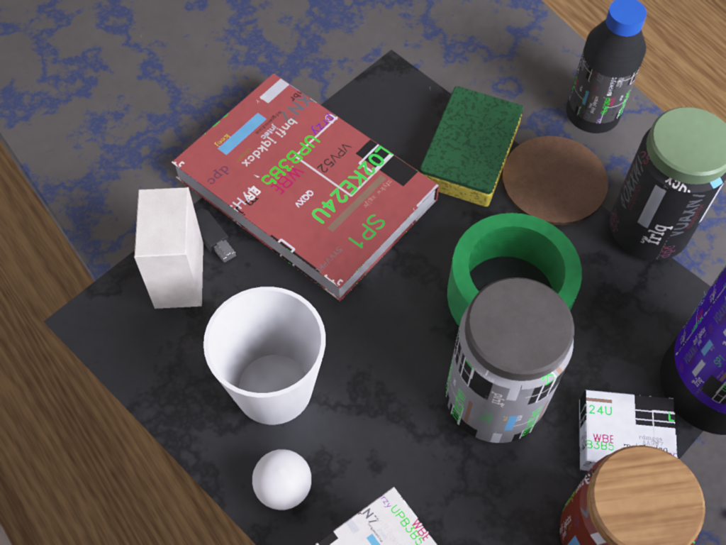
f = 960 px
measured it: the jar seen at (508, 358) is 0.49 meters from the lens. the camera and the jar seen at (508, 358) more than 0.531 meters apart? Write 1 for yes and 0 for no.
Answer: 0
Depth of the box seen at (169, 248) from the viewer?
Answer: Around 0.563 meters.
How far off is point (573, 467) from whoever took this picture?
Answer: Around 0.57 meters.
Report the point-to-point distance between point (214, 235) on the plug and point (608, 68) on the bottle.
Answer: Around 0.283 meters.
